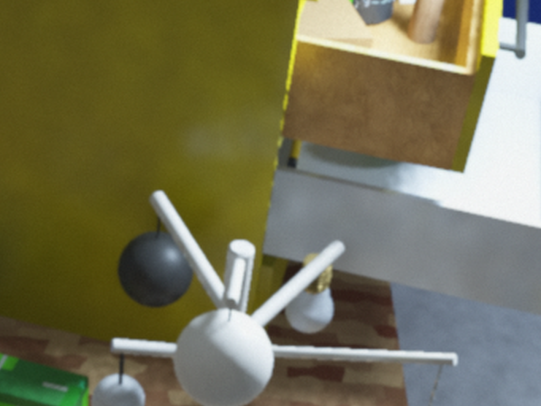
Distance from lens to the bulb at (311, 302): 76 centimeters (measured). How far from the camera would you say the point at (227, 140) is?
The range from the camera to the point at (227, 140) is 74.6 centimeters.
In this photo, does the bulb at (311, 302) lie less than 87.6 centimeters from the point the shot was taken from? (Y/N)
Y.
